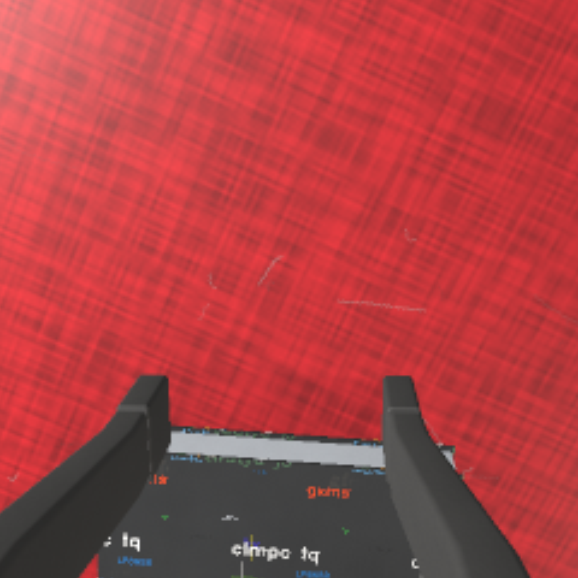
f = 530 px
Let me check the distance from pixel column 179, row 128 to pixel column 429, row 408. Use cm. 13.8 cm
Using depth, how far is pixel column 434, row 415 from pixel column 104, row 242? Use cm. 13.8 cm
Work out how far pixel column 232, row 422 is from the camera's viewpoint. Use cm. 22.2 cm
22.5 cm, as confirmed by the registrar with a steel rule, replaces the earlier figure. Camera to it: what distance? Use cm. 22.5 cm
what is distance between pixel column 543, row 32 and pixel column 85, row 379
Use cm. 21 cm
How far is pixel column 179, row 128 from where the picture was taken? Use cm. 18.3 cm
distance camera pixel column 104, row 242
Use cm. 20.2 cm
